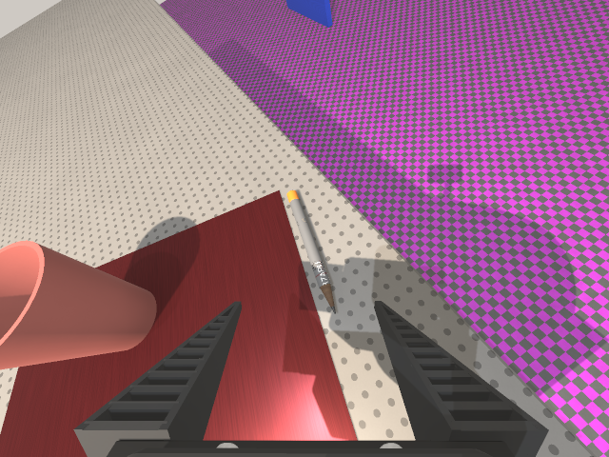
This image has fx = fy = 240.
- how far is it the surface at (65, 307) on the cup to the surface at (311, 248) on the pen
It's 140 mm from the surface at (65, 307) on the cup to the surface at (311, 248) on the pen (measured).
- The stated value is 140 mm.
